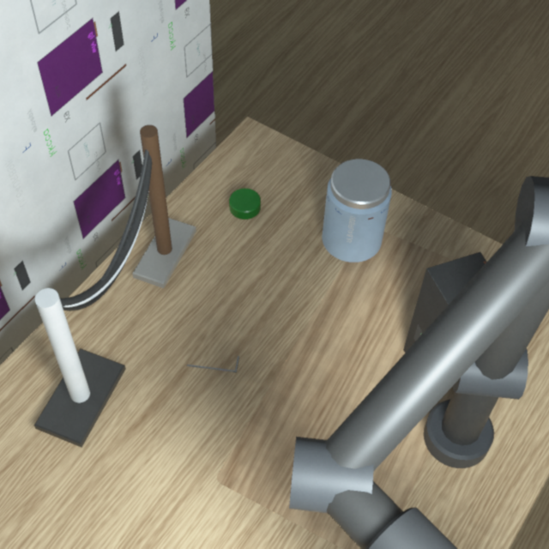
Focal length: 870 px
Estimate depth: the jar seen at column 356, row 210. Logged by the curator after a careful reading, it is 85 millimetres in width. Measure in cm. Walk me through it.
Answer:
Actual span = 8.5 cm, as given
Edges: (326, 204), (386, 216)
Span in pixels = sqrt((386 - 326)^2 + (216 - 204)^2) = 61 px
Distance = focal length * actual span / span in pixels = 870 * 8.5 / 61 = 121.2 cm
